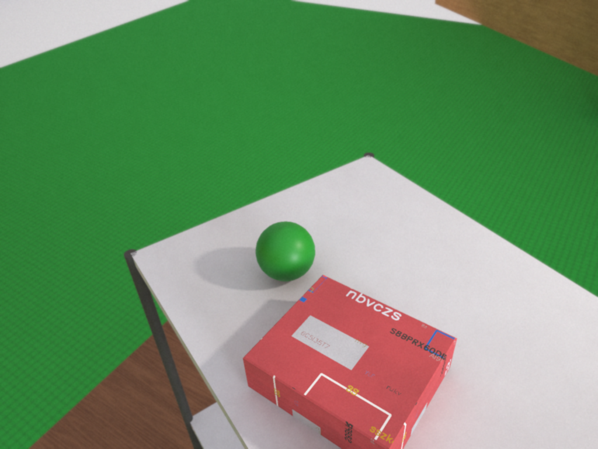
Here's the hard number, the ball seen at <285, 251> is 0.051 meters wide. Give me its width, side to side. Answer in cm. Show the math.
Physical span ≈ 5.1 cm (as stated)
Answer: 5.1 cm
